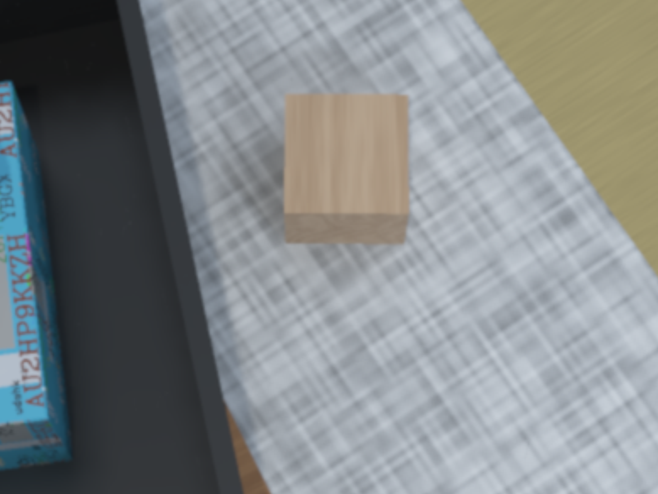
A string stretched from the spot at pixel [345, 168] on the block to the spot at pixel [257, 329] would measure 8 cm.
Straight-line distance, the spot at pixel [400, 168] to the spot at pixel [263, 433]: 12 cm.
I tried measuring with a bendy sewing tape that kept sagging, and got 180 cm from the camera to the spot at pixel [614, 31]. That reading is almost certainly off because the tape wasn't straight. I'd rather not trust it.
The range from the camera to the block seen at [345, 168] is 93 cm.
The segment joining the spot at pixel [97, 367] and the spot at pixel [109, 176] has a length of 8 cm.
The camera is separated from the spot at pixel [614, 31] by 173 cm.
